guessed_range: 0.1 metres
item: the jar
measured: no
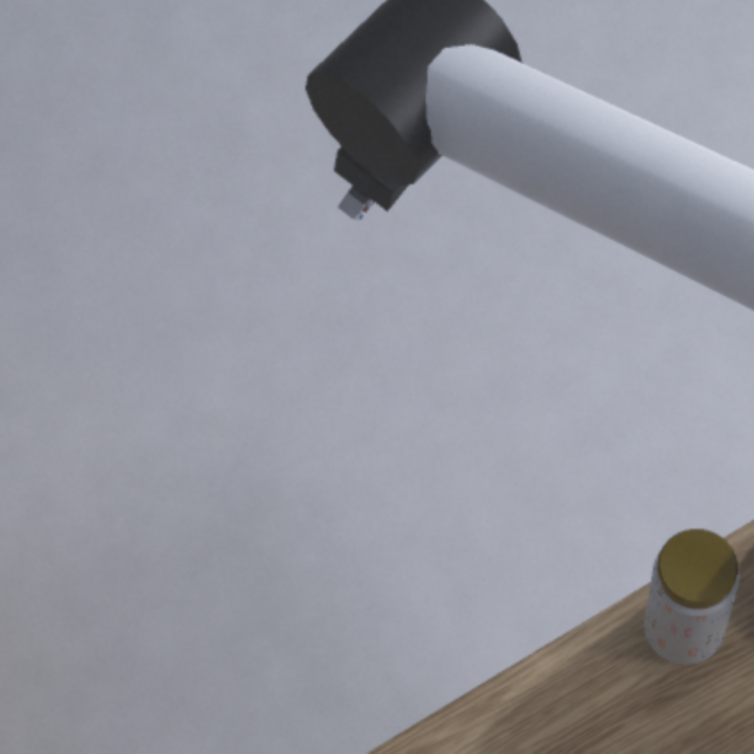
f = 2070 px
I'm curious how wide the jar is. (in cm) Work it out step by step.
Distance from the camera ≈ 158.4 cm
Opposite edges: (650, 586), (731, 606)
Span in pixels = √((731 - 650)² + (606 - 586)²) = 83 px
Real span = distance from the camera · span in pixels / focal length = 158.4 · 83 / 2070 = 6.4 cm
